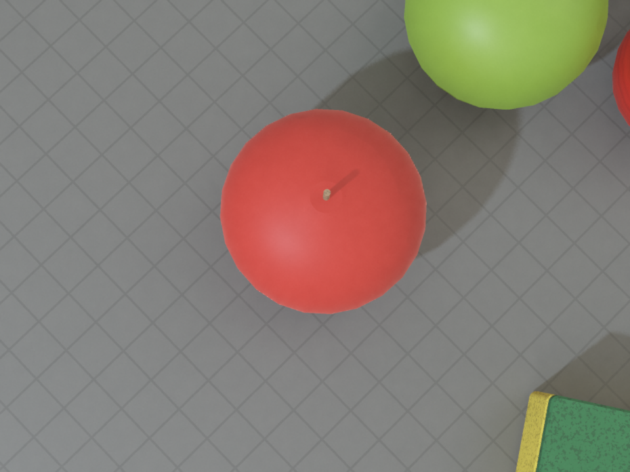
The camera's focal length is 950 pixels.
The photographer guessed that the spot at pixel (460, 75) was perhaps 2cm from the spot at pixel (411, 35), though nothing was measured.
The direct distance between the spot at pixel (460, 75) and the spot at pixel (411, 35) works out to 3cm.
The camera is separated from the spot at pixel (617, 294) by 42cm.
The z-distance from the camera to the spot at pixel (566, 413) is 38cm.
